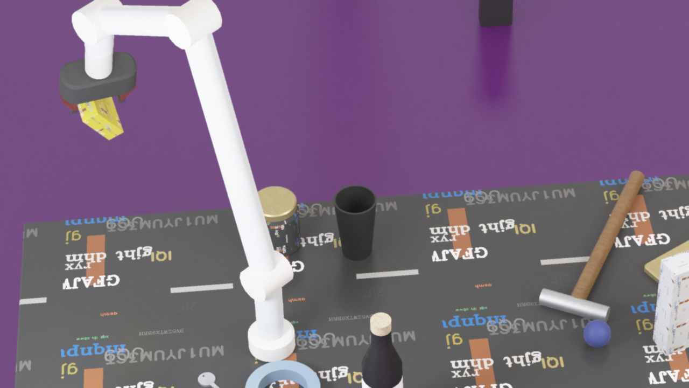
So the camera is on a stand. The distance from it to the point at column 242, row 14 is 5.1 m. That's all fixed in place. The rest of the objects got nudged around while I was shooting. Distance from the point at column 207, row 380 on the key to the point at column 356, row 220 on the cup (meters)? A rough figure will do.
0.4

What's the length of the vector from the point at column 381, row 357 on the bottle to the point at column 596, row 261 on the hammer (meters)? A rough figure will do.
0.5

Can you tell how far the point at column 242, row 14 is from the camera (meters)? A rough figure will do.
5.1

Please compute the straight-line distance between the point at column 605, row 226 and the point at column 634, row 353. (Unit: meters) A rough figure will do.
0.3

